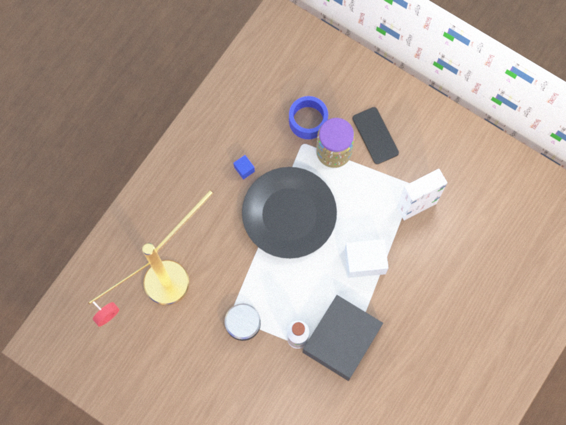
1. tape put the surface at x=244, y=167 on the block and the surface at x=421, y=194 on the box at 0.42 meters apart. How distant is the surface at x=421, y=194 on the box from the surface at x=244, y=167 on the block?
0.42 meters
